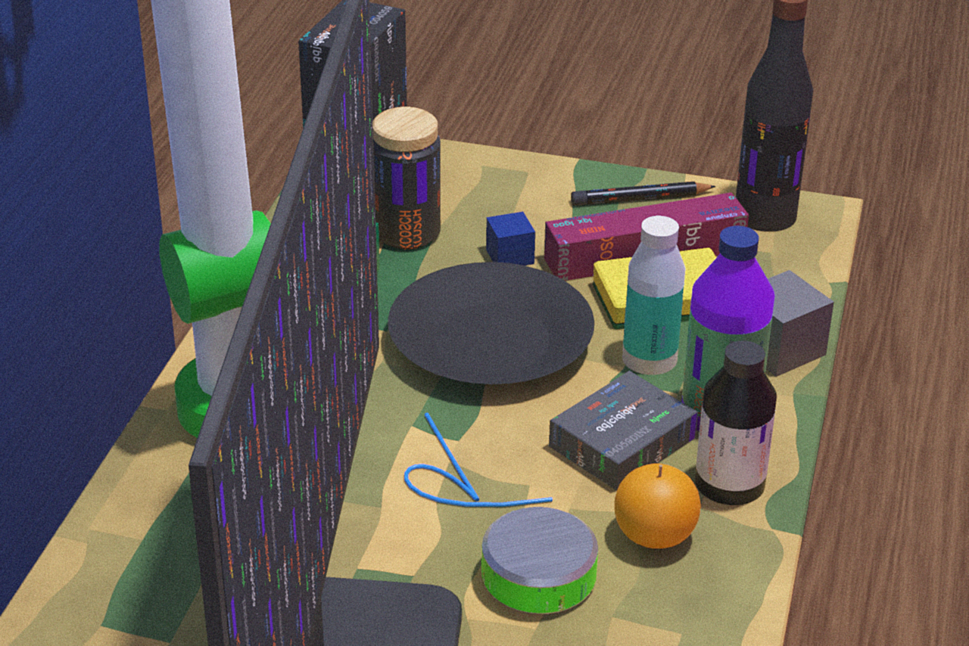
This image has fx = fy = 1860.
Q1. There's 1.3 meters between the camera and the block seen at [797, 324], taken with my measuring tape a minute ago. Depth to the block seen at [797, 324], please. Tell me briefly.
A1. No need to estimate: it's 1.3 meters.

